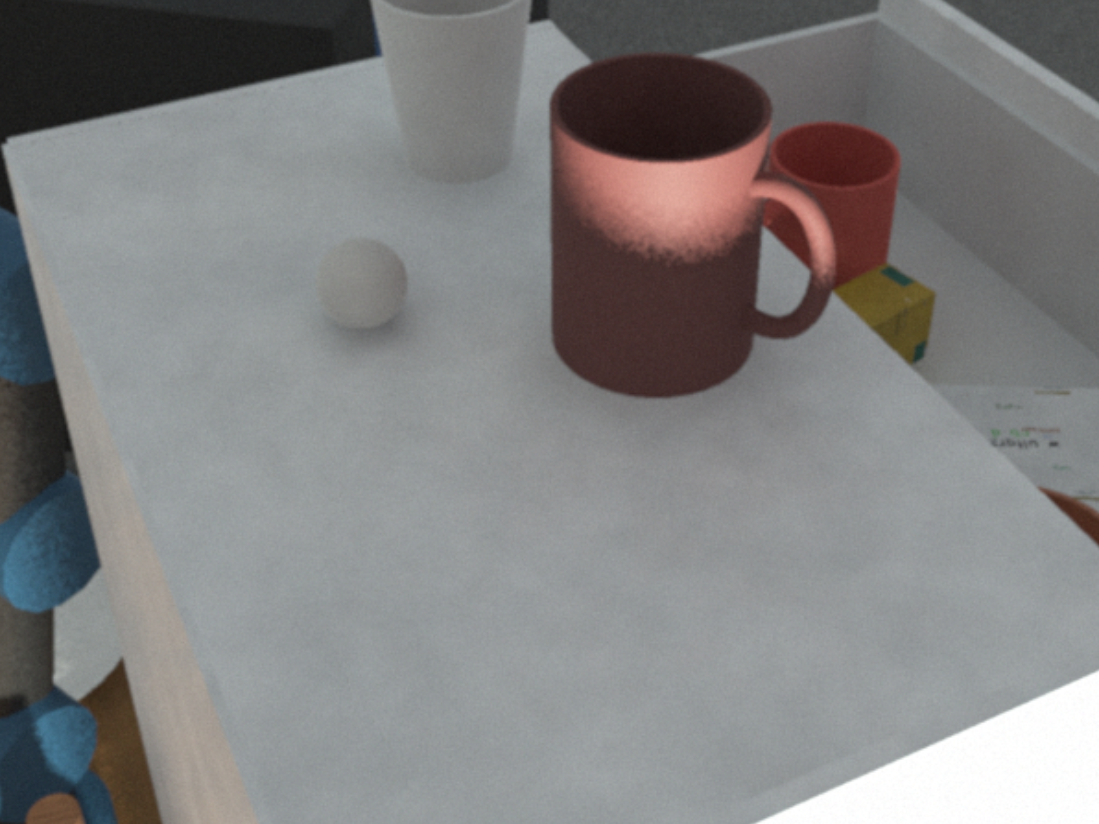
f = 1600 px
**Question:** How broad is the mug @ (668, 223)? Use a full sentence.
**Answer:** The span of the mug @ (668, 223) from edge to edge is 11 cm.

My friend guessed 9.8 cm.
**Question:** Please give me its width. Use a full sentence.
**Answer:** For the mug @ (668, 223), the width is 11 cm.

